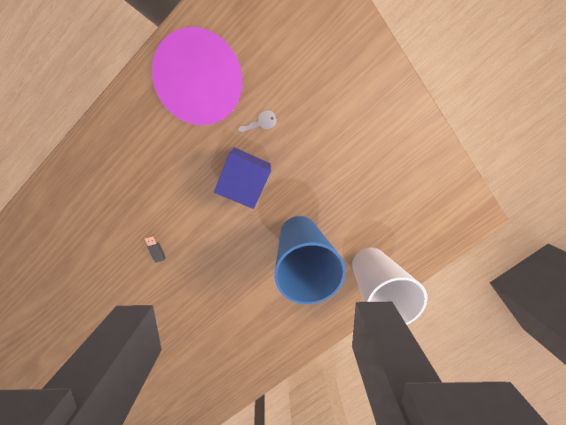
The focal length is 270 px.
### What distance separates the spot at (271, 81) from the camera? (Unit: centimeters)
roughly 32.4 cm

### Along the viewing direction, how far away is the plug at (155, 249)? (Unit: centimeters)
roughly 38.1 cm

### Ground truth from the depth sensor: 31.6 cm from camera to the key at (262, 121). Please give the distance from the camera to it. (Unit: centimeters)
31.6 cm

